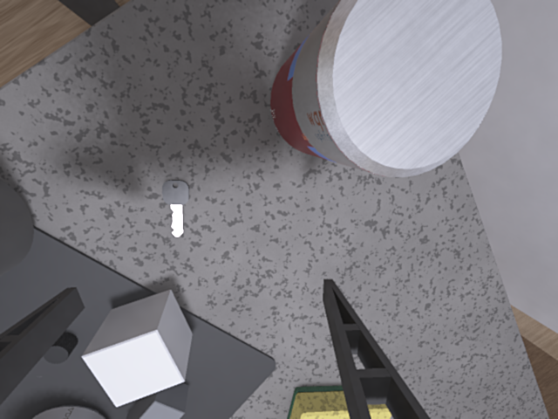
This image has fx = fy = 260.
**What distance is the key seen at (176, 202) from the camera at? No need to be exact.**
19 centimeters

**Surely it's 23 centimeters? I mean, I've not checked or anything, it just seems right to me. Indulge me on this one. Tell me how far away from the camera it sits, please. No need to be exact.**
19 centimeters

